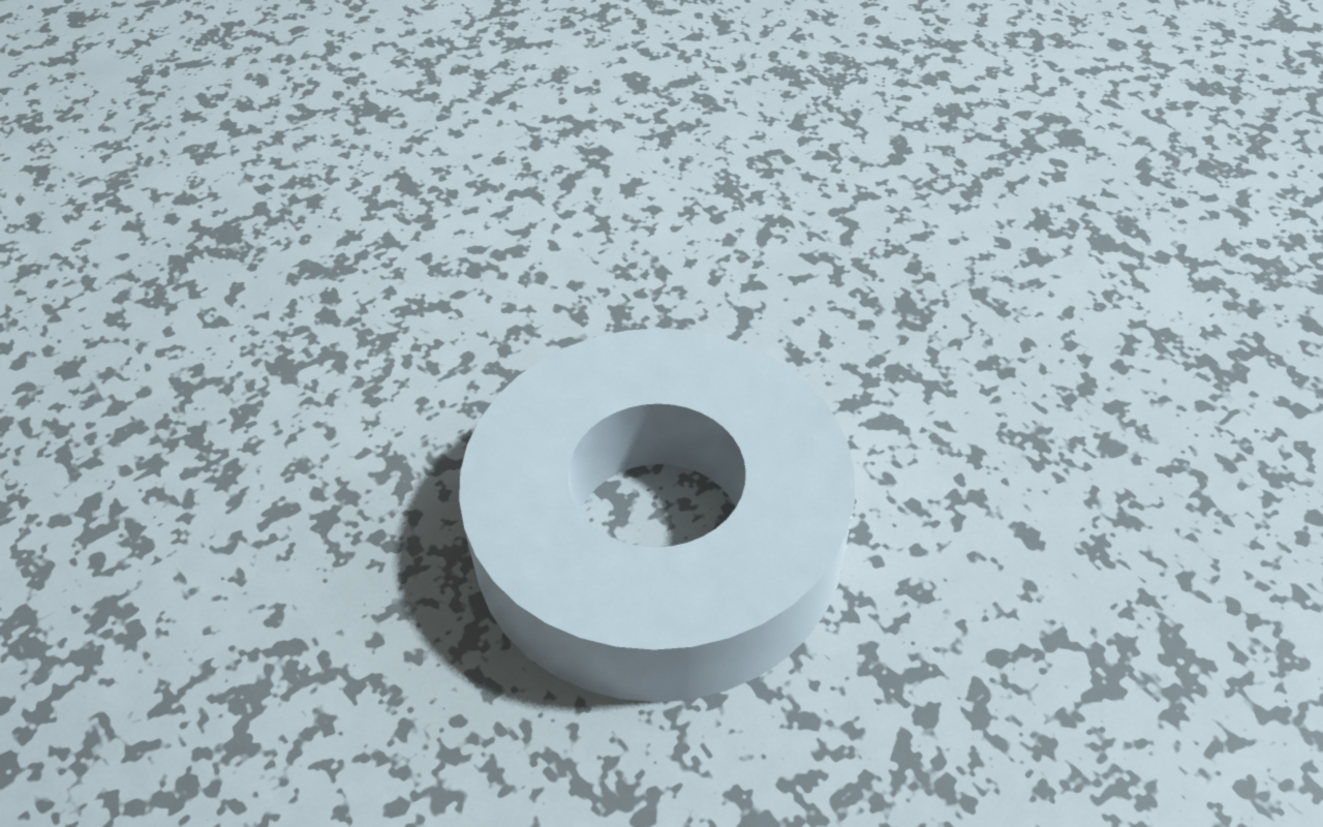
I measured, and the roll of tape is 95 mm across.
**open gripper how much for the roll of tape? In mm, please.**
95 mm.

